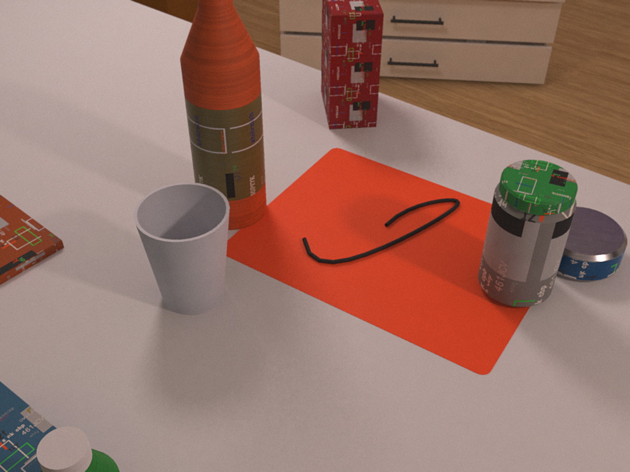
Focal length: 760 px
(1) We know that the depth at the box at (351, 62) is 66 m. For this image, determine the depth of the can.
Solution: Approximately 0.753 m.
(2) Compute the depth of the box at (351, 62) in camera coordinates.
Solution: About 0.917 m, going by the photo. Is 66 m a typo?
